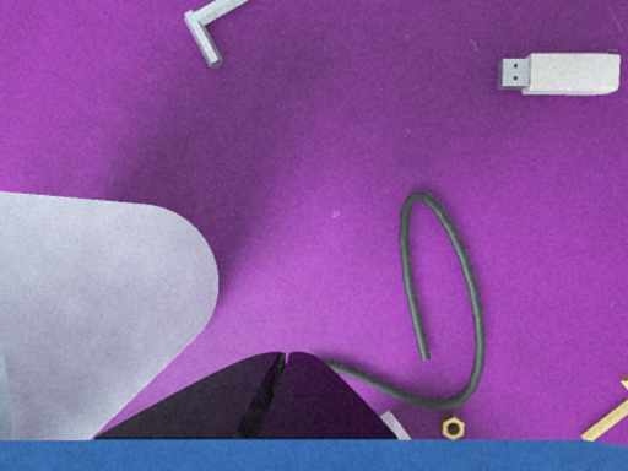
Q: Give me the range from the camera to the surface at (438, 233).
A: 16.3 cm from the camera.
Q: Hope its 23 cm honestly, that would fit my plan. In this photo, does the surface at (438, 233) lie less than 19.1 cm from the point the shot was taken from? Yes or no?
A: Yes
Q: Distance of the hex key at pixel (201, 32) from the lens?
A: Depth: 15.4 cm.
